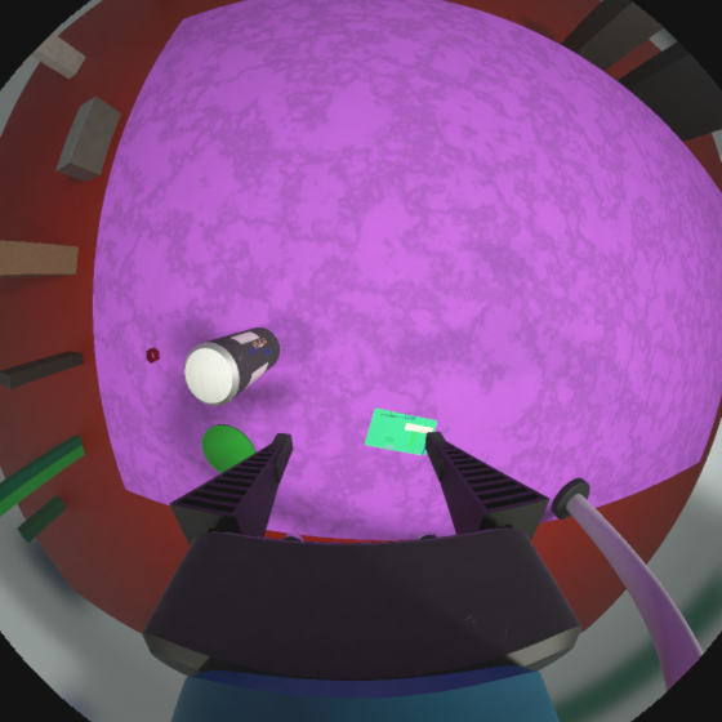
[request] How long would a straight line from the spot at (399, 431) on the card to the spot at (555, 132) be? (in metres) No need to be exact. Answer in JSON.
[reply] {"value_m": 0.54}
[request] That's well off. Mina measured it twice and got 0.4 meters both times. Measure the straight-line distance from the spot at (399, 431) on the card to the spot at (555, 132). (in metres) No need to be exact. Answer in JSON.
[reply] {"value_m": 0.4}
